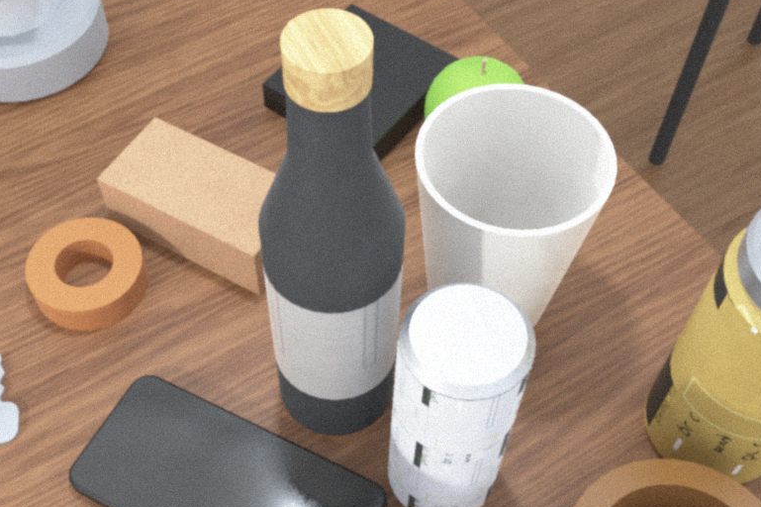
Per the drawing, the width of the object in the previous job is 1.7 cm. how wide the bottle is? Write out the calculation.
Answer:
Depth ≈ 38.3 cm
Endpoints: (258, 222), (405, 222)
Apparent size = 405 − 258 = 147 px
Focal length ≈ 970 px
Real size = depth × apparent size / focal length = 38.3 × 147 / 970 = 5.8 cm
